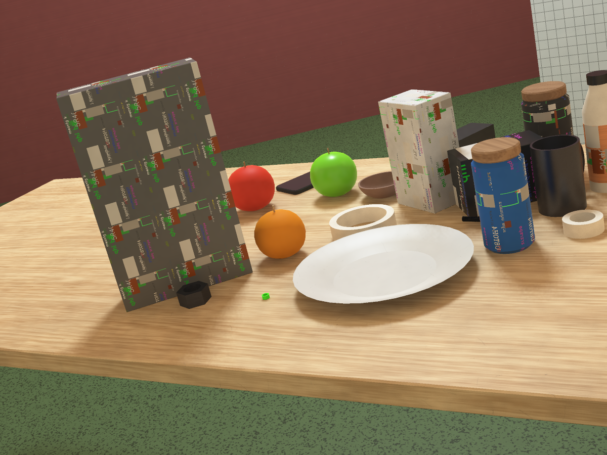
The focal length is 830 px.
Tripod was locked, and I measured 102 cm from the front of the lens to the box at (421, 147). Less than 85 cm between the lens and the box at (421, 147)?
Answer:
No.
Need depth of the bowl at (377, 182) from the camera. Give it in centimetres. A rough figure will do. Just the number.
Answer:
118
